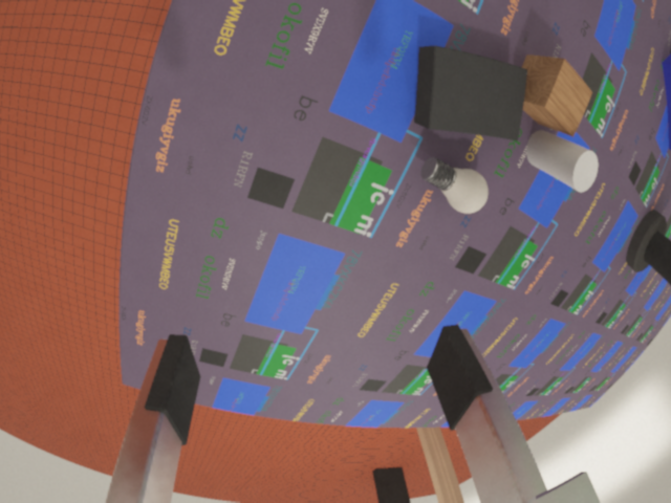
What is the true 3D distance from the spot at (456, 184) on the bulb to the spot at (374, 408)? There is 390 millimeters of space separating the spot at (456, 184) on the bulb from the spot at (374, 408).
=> The stated value is 390 millimeters.
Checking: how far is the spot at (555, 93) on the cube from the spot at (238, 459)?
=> It comes to 3854 millimeters.
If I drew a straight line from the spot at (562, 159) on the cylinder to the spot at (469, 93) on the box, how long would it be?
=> 111 millimeters
